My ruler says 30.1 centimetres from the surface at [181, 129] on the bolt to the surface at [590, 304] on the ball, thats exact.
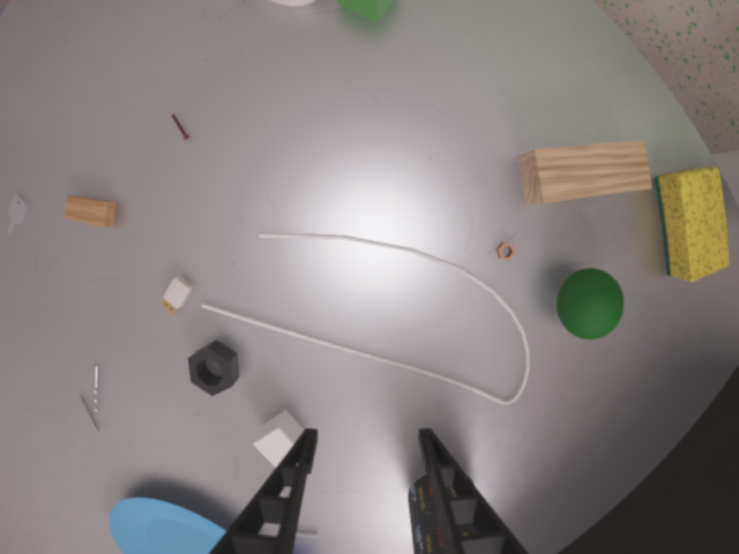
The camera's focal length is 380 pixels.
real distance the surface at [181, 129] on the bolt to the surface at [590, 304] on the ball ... 30.1 centimetres.
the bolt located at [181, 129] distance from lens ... 23.9 centimetres.
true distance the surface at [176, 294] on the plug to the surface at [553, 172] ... 26.9 centimetres.
